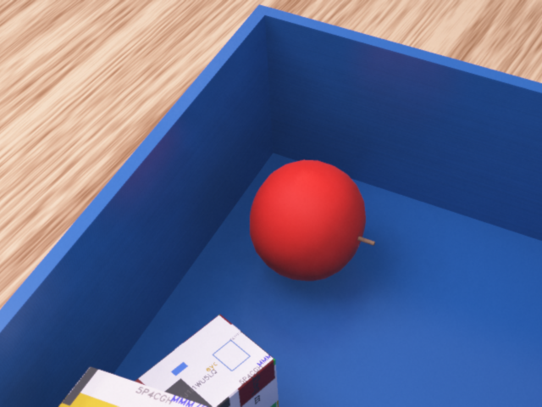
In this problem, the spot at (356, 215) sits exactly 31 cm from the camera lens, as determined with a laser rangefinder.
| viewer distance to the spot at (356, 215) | 31 cm |
